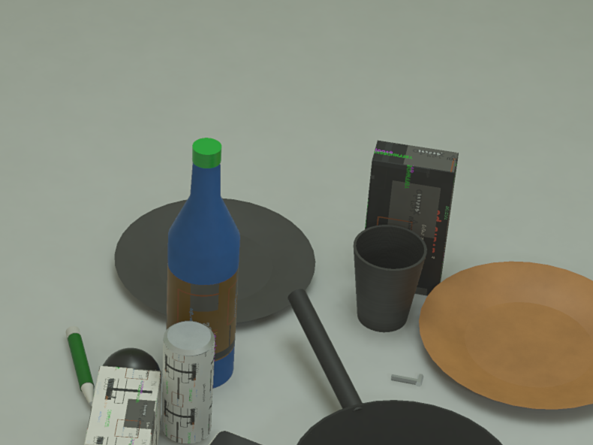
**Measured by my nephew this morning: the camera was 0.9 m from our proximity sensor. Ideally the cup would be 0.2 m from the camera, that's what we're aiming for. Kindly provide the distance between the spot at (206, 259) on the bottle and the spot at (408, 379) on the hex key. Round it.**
Around 0.3 m.

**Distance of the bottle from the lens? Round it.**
Its depth is about 1.9 m.

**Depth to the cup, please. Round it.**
Maybe 2.1 m.

